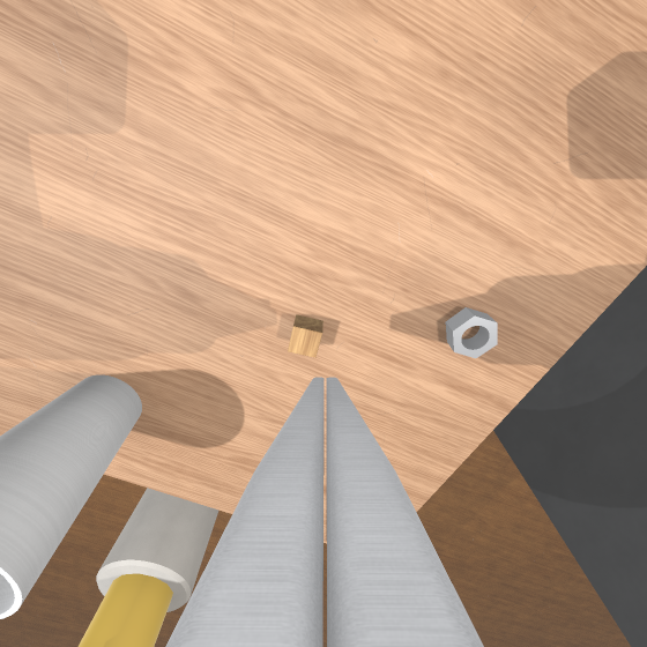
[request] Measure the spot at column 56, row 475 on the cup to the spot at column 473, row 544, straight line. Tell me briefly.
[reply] Straight line: 1849 mm.
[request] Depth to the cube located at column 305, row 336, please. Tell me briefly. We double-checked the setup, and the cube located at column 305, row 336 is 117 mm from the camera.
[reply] That's 117 mm.
